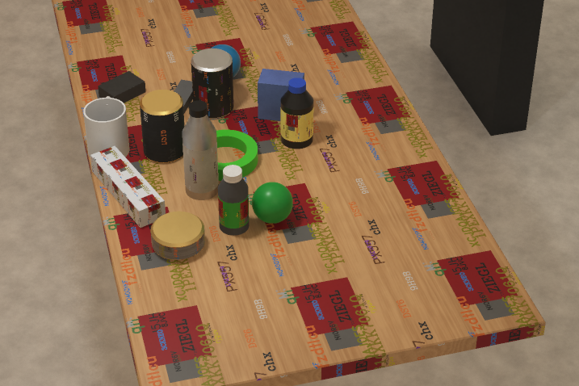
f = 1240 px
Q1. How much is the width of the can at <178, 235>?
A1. The physical width of the can at <178, 235> comes out to 0.08 m.

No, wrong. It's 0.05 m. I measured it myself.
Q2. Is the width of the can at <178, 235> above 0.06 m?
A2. Nope.

